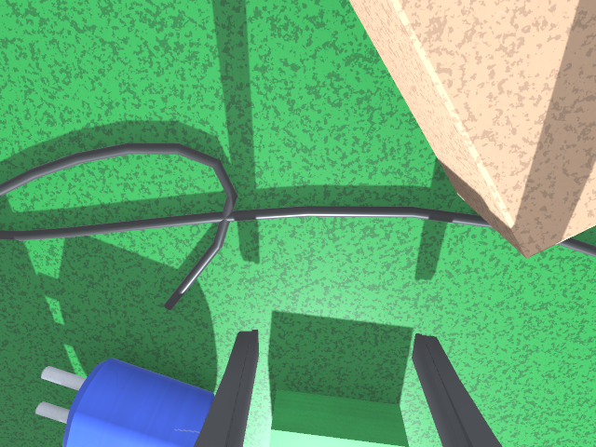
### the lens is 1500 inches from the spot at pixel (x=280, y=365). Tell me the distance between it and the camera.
It looks closer to 5.5 inches, so I'd double-check that 1500 inches.

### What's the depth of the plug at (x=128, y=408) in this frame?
around 4.9 inches

